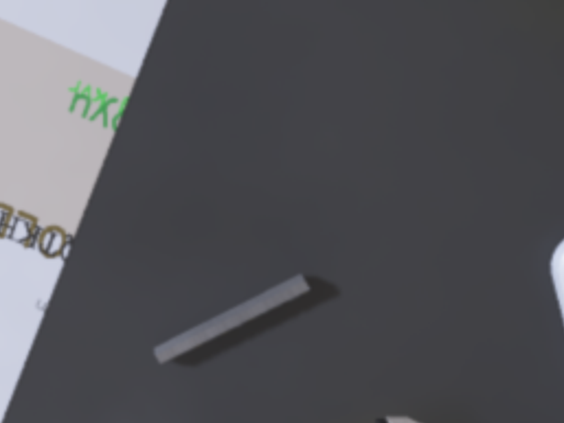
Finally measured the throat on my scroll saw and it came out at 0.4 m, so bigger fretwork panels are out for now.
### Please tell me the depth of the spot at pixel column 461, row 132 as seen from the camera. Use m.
0.22 m

